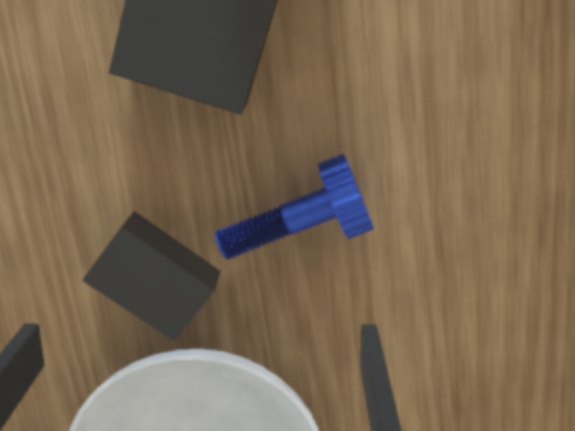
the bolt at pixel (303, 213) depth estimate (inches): 14.4
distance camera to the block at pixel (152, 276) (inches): 15.1
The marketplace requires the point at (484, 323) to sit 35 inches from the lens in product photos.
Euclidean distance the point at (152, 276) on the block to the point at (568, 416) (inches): 11.9
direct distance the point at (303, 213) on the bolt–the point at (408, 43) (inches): 4.6
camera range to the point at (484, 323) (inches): 16.7
